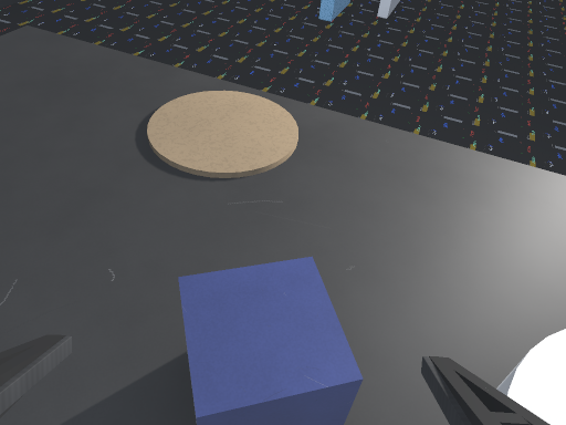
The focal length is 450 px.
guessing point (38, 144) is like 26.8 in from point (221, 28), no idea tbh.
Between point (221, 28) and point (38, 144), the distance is 99 in.
